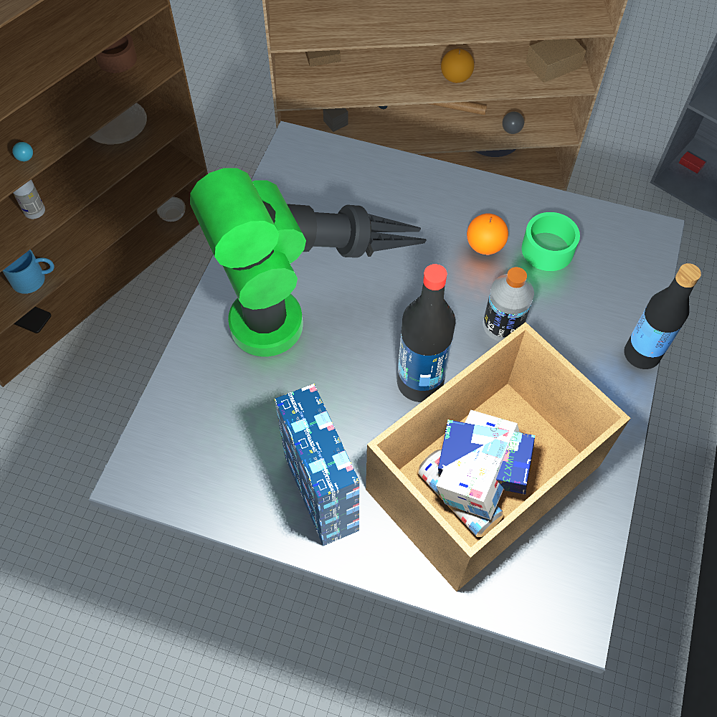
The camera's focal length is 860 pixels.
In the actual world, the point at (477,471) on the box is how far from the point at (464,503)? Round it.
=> 5 cm
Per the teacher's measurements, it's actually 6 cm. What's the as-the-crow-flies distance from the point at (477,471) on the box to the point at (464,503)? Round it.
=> 6 cm
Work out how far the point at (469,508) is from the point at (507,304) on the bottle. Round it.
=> 38 cm
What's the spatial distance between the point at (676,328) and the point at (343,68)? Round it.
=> 135 cm
